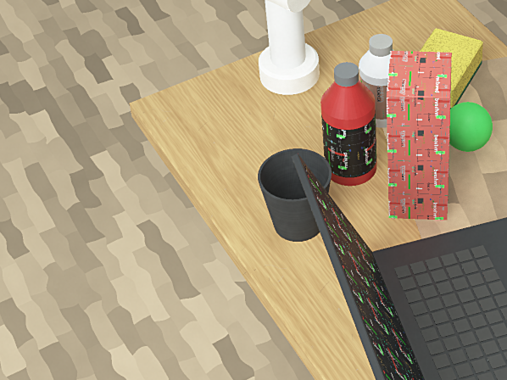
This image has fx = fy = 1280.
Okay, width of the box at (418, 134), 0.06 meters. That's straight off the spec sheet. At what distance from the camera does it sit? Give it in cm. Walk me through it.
Physical size ≈ 6.0 cm, as given
Edge pixels: (387, 134), (448, 136)
Size in pixels = √((448 - 387)² + (136 - 134)²) = 61 px
Depth = focal length · physical size / size in pixels = 1280 · 6.0 / 61 = 125.9 cm
